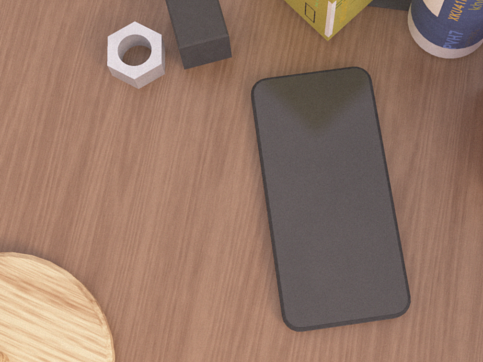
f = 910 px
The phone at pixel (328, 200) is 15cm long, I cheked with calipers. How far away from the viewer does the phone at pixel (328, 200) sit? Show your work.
Real span = 15.0 cm, as given
Endpoints: (312, 71), (348, 324)
Span in pixels = √((348 - 312)² + (324 - 71)²) = 256 px
Distance from the camera = focal length · real span / span in pixels = 910 · 15.0 / 256 = 53.3 cm
